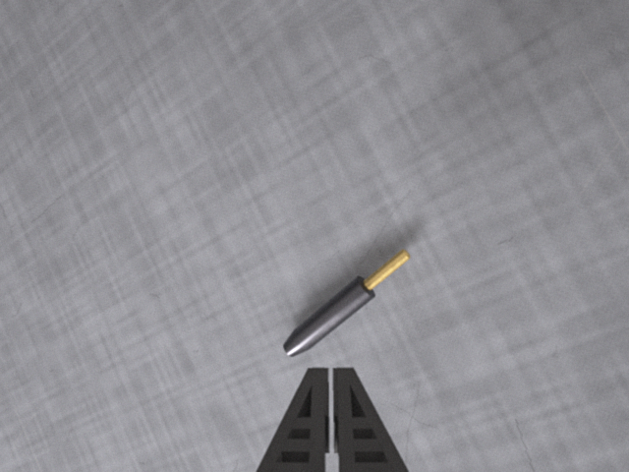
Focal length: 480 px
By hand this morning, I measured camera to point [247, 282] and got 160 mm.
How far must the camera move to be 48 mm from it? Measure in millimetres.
112
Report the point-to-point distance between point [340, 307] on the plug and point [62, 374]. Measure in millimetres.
127
